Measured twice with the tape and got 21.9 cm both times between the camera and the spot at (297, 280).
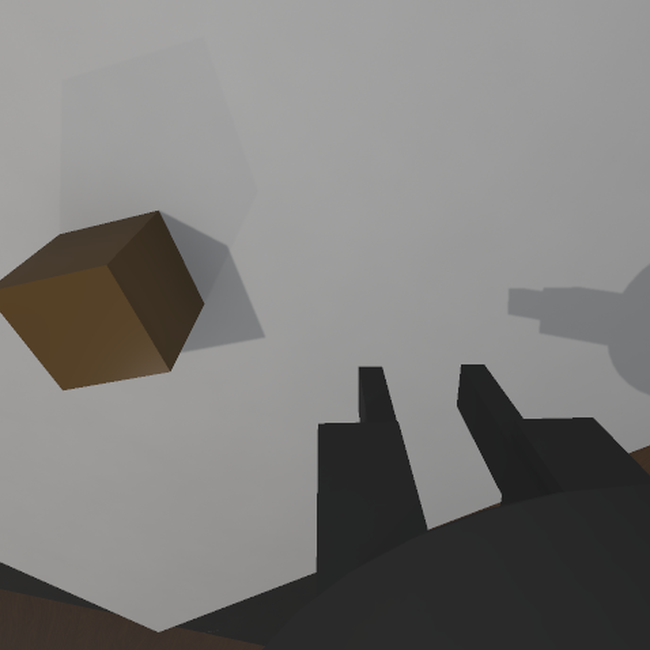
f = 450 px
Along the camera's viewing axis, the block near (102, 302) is 16.9 cm out.
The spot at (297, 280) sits 21.9 cm from the camera.
